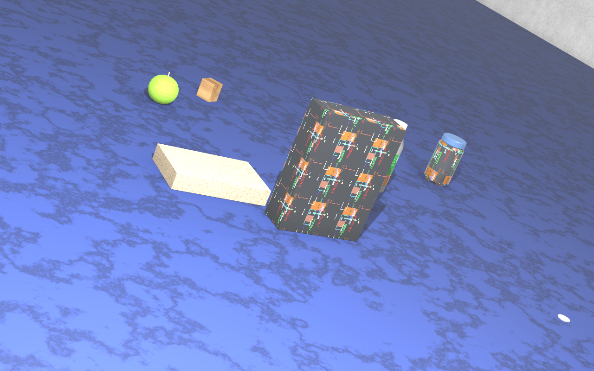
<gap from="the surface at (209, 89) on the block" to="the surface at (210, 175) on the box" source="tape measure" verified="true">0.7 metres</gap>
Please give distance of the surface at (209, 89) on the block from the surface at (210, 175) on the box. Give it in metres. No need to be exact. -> 0.7 metres
